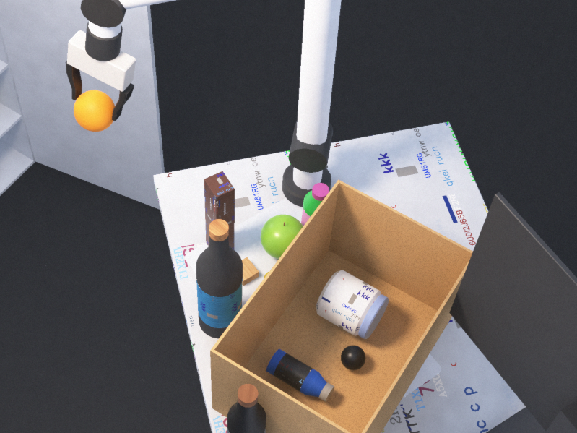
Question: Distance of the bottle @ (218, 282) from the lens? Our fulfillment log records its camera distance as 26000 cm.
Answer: About 162 cm, going by the photo. Is 26000 cm a typo?

